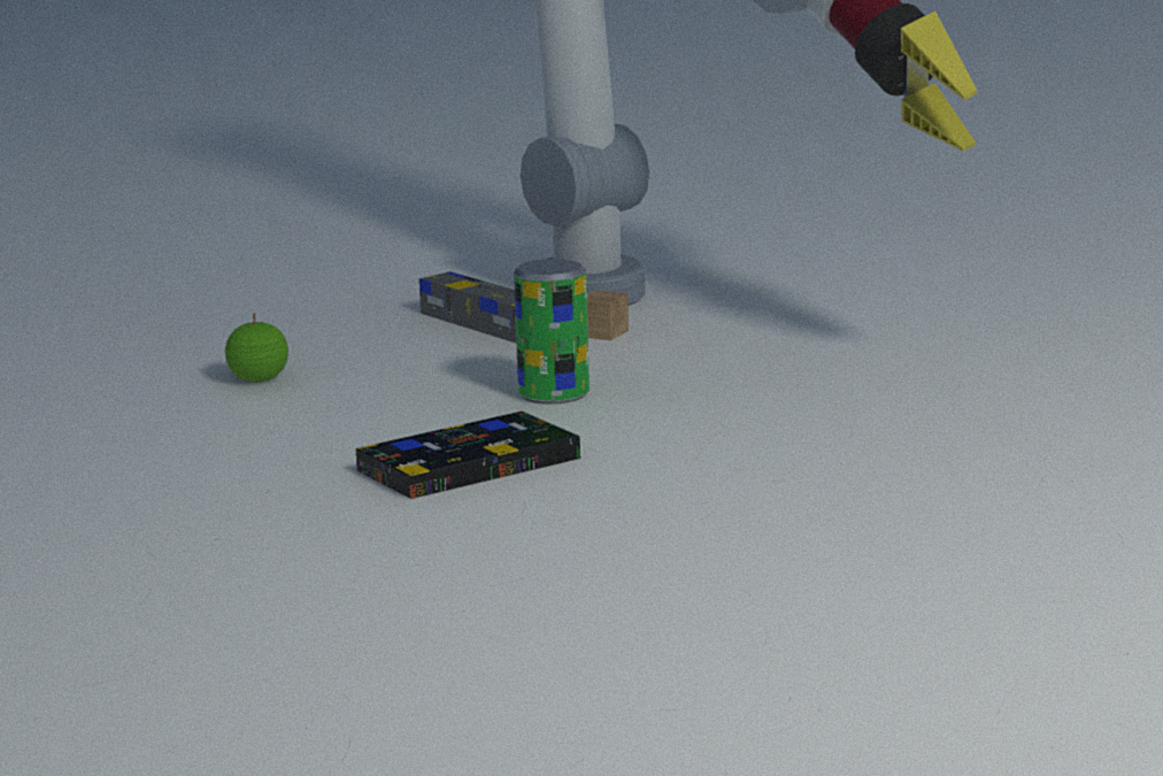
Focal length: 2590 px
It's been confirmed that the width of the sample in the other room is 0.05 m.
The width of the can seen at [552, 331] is 0.06 m.
